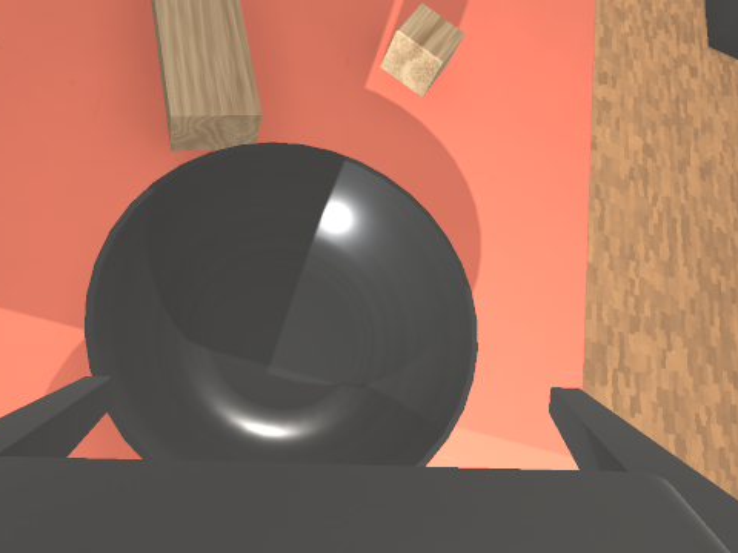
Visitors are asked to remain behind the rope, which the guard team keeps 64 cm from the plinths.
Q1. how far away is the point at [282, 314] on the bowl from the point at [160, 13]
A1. About 17.5 cm, straight-line.

